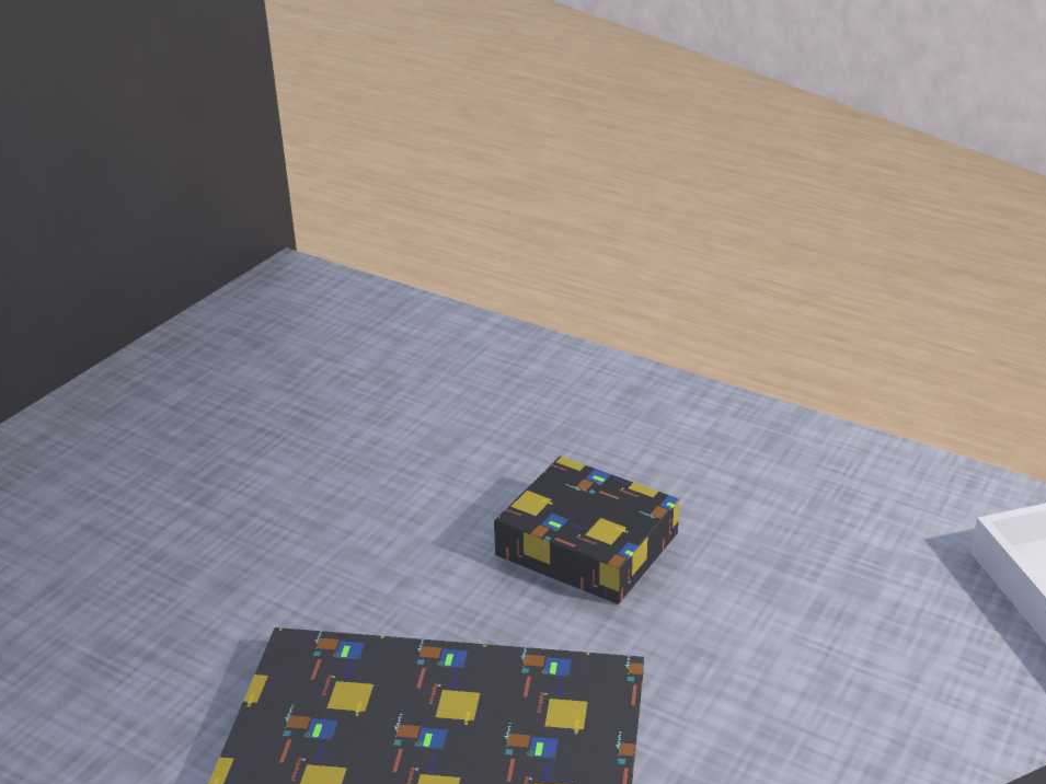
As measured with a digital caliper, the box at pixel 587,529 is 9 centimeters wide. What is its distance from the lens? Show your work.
Physical size = 9.0 cm (your figure)
Edges: (516, 498), (658, 555)
Apparent size = √((658 − 516)² + (555 − 498)²) = 153 px
Focal length ≈ 1350 px
Depth = focal length × physical size ÷ apparent size = 1350 × 9.0 ÷ 153 = 79.4 cm
